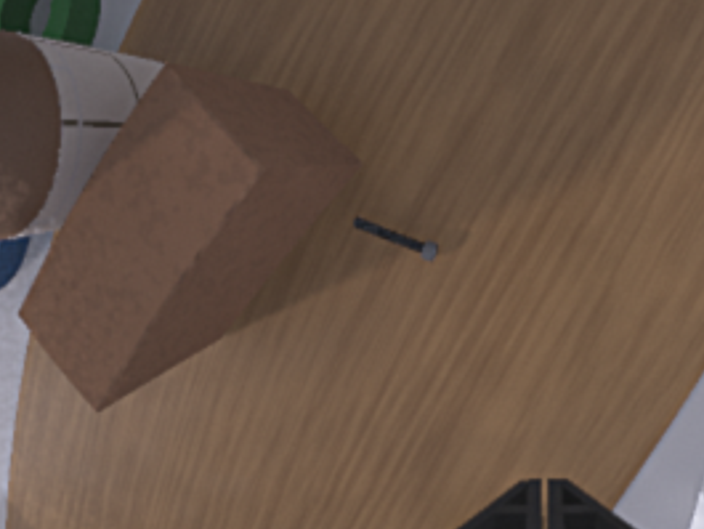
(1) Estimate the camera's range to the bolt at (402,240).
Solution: About 20 cm.
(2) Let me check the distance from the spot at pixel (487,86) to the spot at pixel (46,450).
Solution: About 25.5 cm.
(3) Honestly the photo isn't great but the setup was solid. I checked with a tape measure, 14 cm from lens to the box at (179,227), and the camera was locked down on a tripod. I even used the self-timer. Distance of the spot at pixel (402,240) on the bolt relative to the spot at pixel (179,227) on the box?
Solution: About 7.9 cm.
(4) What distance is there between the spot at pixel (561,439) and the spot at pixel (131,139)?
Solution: About 15.8 cm.
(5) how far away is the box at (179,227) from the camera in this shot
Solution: 14 cm.
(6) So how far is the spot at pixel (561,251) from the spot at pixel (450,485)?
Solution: About 9.1 cm.
